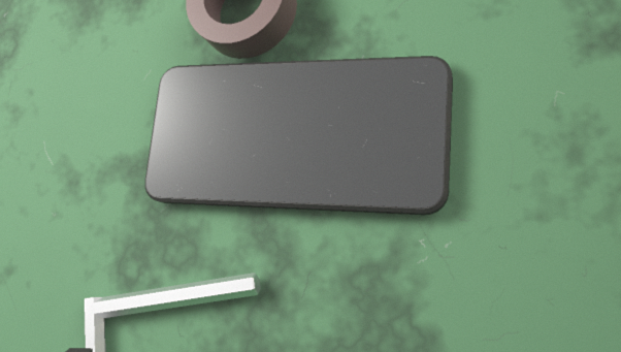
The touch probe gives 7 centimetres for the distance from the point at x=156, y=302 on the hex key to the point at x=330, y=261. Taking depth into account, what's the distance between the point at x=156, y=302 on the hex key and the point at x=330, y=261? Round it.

7 centimetres

